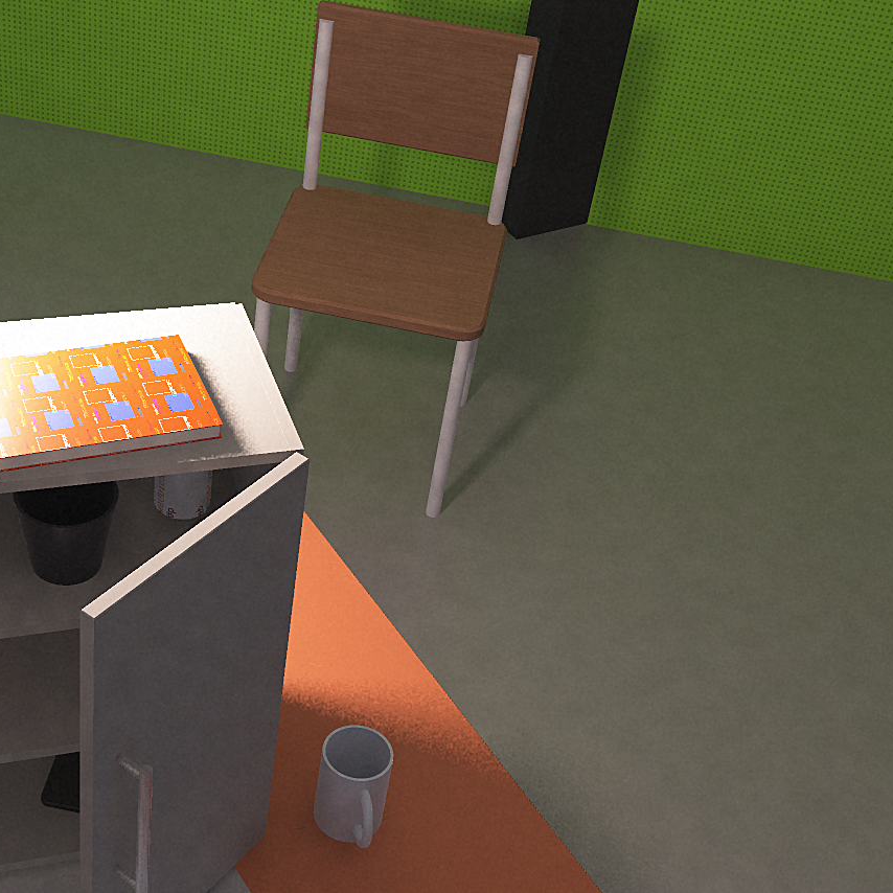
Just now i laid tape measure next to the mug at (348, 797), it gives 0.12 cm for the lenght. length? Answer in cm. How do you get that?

0.12 cm can't be right, so I'll go by the picture.
Depth ≈ 161.6 cm
Endpoints: (341, 841), (363, 726)
Span in pixels = √((363 − 341)² + (841 − 726)²) = 117 px
Focal length ≈ 1580 px
Real span = depth × span in pixels / focal length = 161.6 × 117 / 1580 = 12.0 cm
